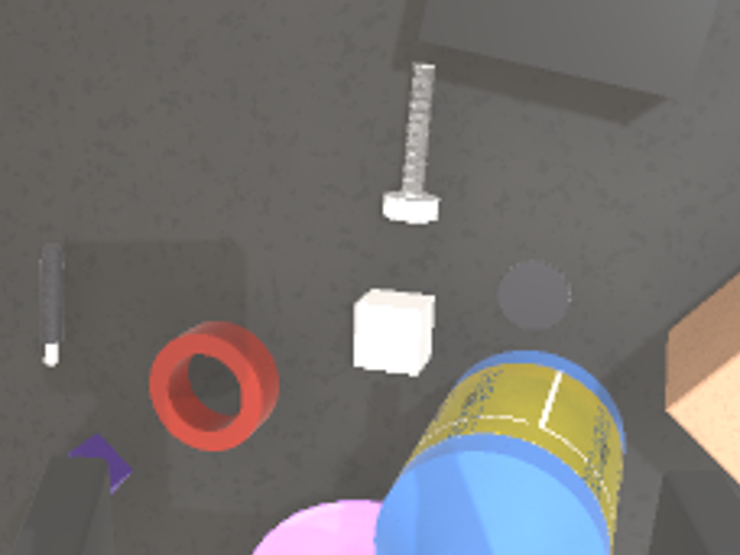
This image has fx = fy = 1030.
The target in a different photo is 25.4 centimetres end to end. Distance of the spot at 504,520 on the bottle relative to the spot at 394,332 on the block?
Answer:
Roughly 10.4 centimetres.
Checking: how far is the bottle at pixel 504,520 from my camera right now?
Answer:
Roughly 27.7 centimetres.
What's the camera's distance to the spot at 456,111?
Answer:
Roughly 36.8 centimetres.
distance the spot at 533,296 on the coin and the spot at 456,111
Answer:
Roughly 7.1 centimetres.
